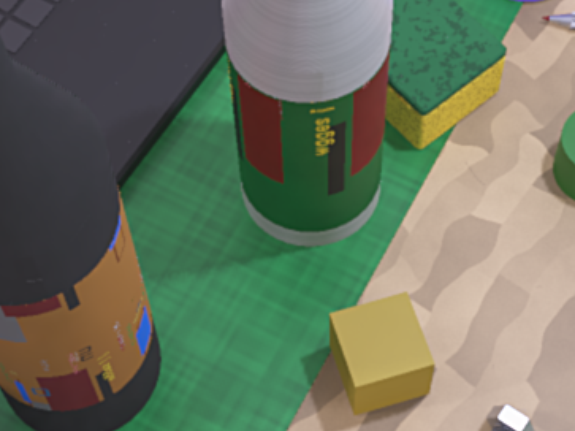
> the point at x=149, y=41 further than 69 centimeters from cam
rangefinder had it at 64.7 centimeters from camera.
No
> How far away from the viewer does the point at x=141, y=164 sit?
62.9 centimeters
